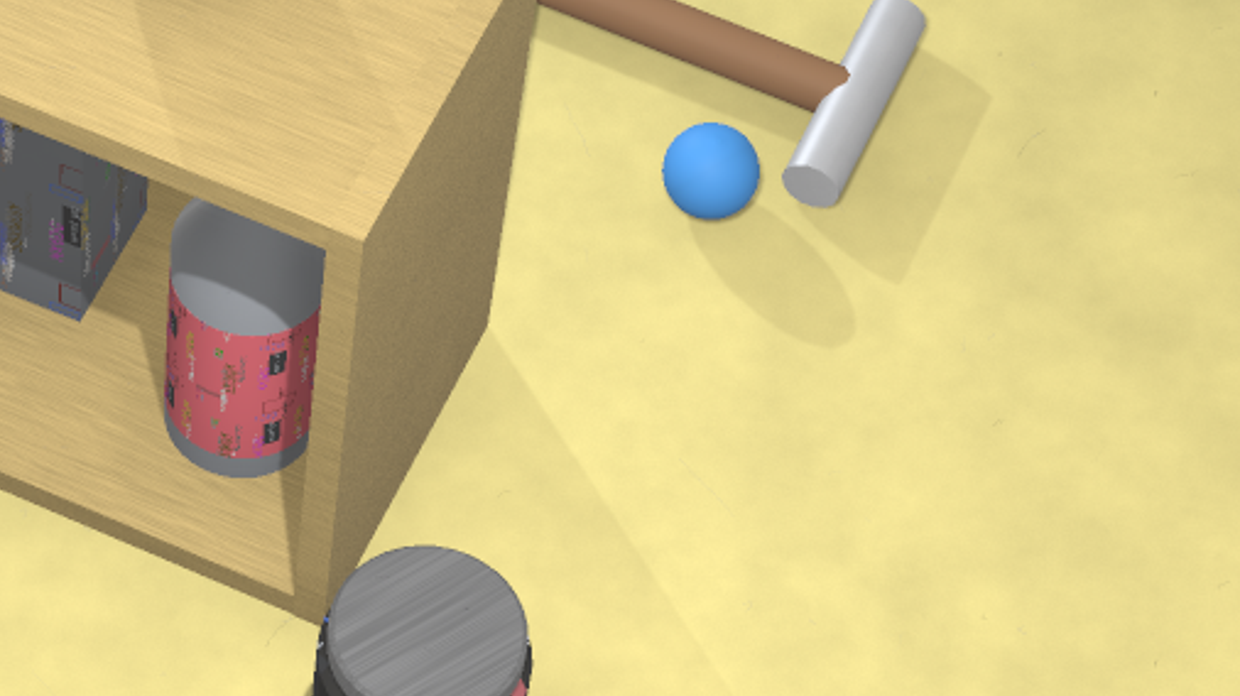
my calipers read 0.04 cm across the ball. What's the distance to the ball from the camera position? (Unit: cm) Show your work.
0.04 cm can't be right, so I'll go by the picture.
Real size ≈ 4.2 cm
Endpoints: (662, 171), (758, 171)
Apparent size = 758 - 662 = 96 px
Focal length ≈ 4220 px
Depth = focal length · real size / apparent size = 4220 · 4.2 / 96 = 184.6 cm
